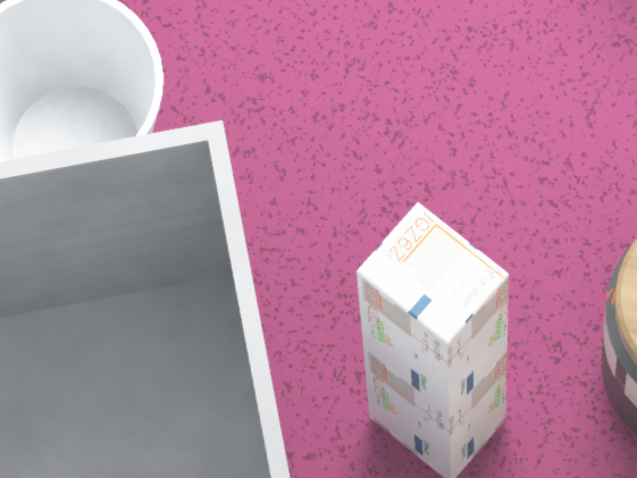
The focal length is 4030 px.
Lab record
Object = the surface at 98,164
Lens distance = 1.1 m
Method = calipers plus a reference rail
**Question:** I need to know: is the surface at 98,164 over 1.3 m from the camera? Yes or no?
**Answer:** no

